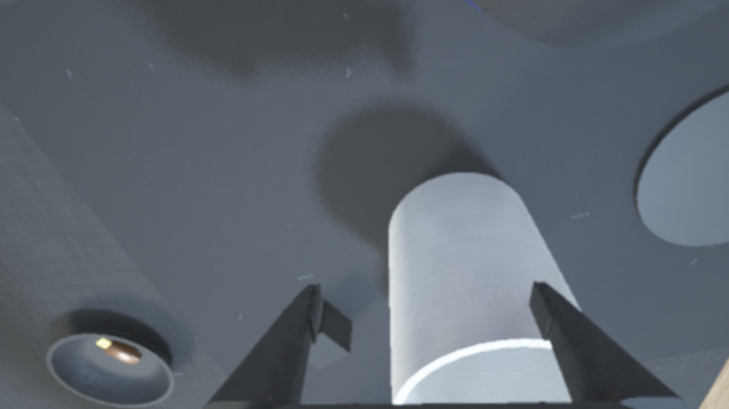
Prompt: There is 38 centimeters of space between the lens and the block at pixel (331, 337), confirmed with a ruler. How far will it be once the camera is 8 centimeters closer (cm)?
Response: That comes to 30 centimeters.

